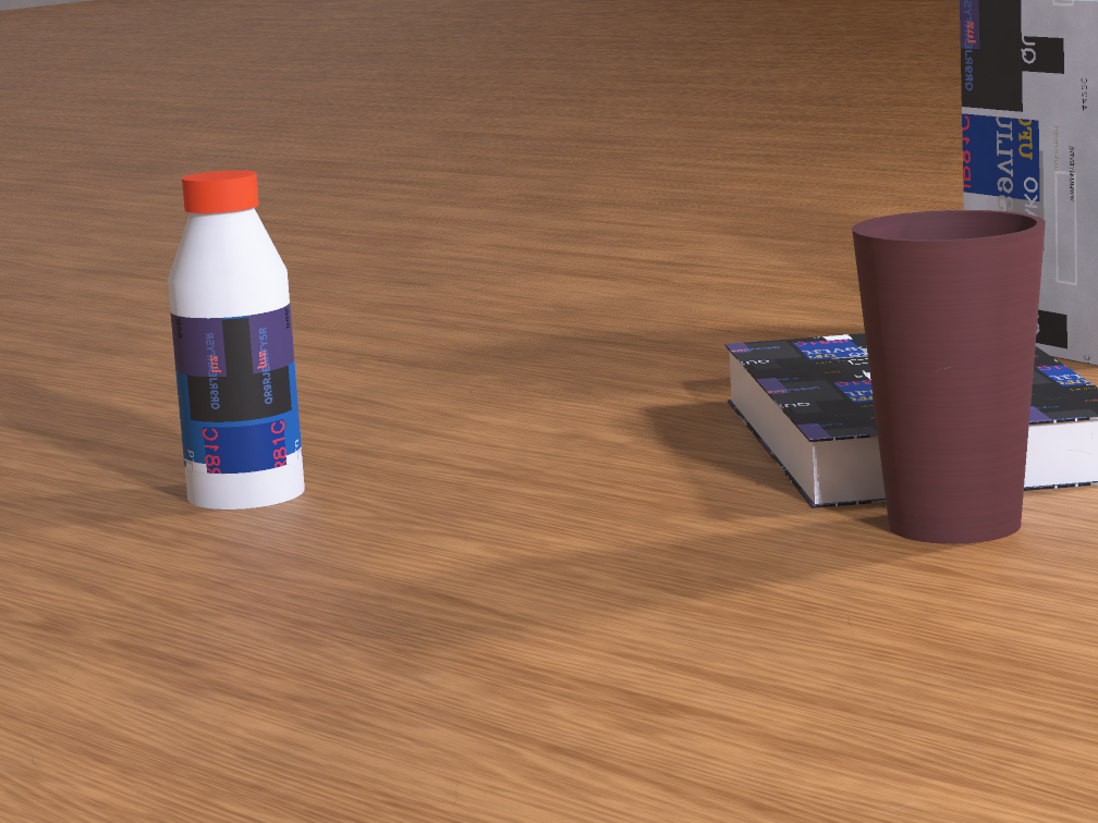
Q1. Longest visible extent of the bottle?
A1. 13.7 cm

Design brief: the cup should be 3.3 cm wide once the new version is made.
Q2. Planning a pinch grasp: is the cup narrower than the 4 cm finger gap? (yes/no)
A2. no

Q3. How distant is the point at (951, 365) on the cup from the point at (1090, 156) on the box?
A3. 30.8 cm

